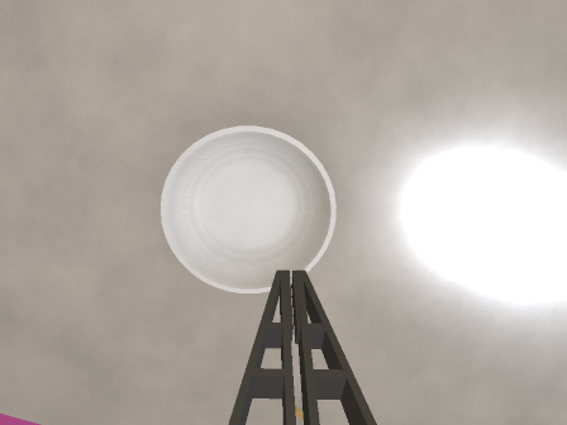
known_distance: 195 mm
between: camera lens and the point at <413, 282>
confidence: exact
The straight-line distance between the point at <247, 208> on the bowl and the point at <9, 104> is 118 mm.
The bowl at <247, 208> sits 173 mm from the camera.
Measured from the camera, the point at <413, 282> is 195 mm away.
